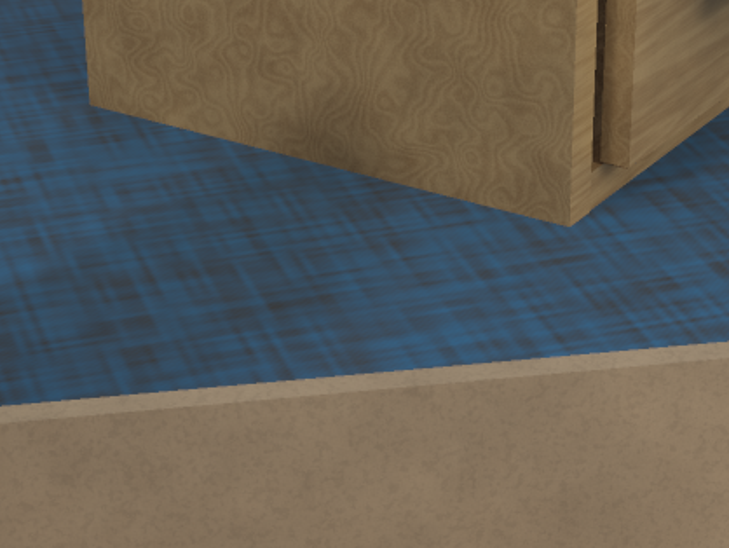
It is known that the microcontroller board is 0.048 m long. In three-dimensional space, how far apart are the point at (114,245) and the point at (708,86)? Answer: Roughly 0.24 m in a straight line.
